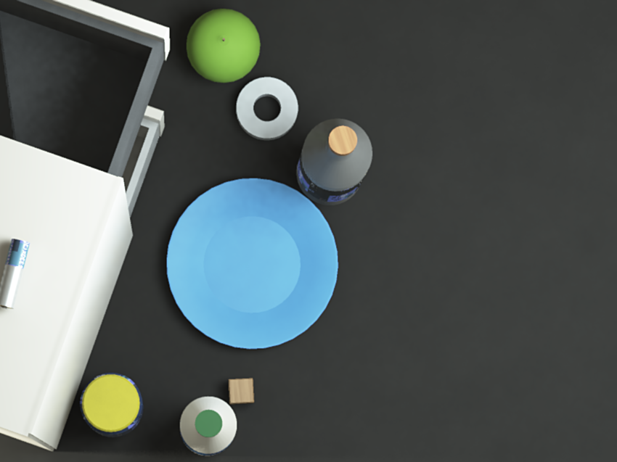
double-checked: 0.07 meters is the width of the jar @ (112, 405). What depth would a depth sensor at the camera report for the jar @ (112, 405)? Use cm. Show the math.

Physical size = 7.0 cm (from the question)
Edge pixels: (89, 382), (134, 427)
Apparent size = √((134 − 89)² + (427 − 382)²) = 64 px
Focal length ≈ 3110 px
Distance = focal length × physical size ÷ apparent size = 3110 × 7.0 ÷ 64 = 340.2 cm
